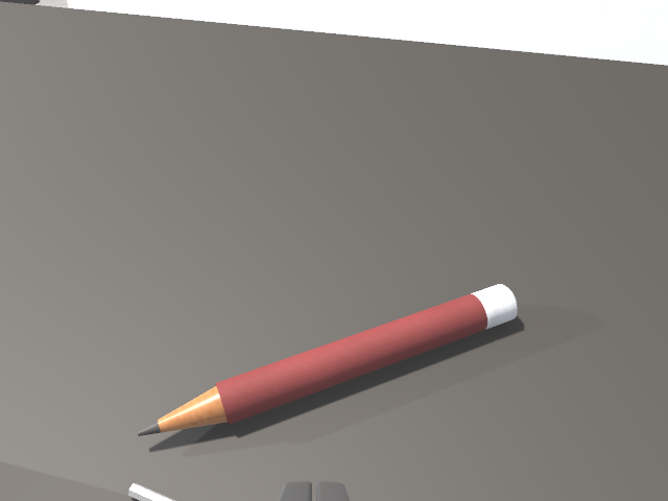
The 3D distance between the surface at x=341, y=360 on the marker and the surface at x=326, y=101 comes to 183 millimetres.
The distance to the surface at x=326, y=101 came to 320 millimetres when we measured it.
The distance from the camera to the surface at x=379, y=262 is 222 millimetres.
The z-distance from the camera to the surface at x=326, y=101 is 320 millimetres.
